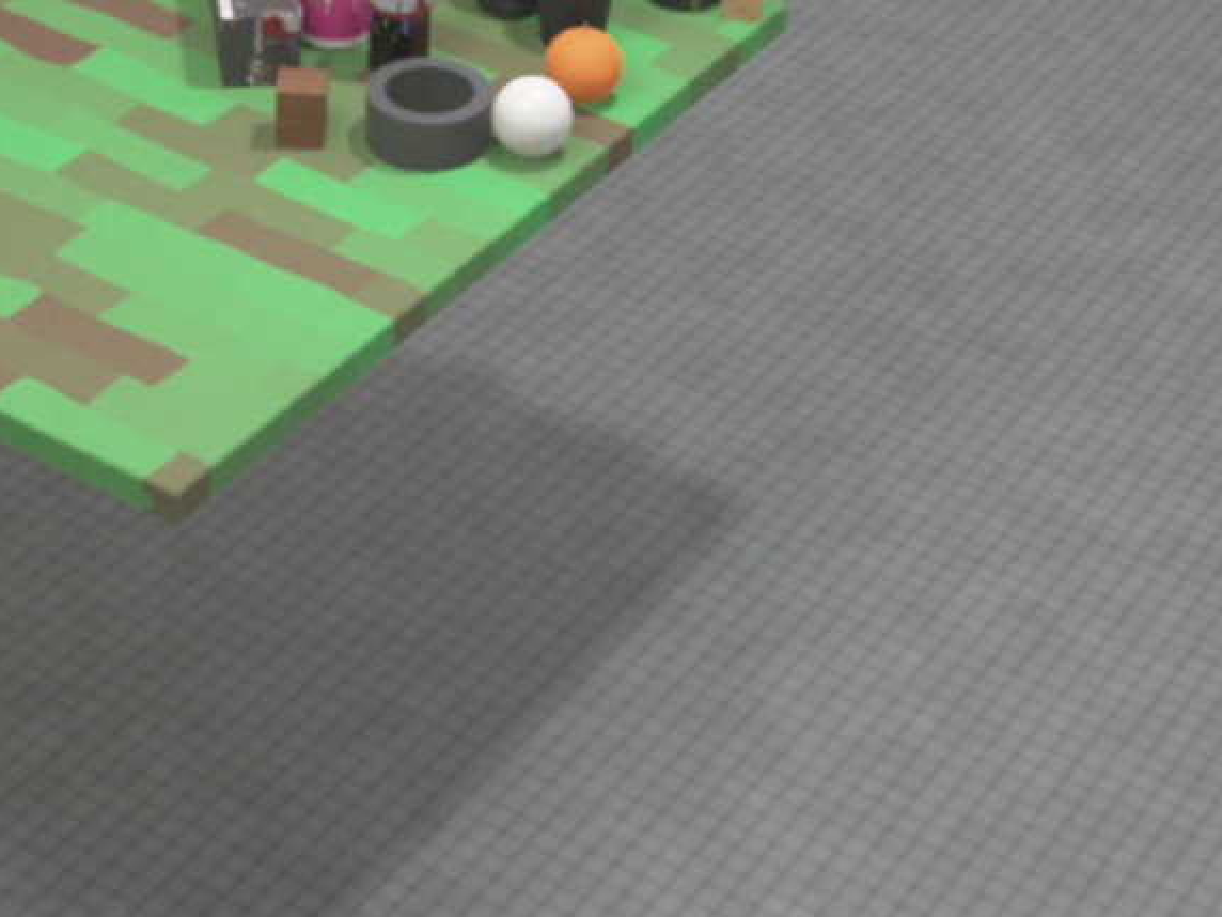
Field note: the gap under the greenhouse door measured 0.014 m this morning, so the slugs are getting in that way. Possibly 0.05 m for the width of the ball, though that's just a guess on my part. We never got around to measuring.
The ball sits 2.7 m from the camera.
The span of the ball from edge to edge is 0.07 m.
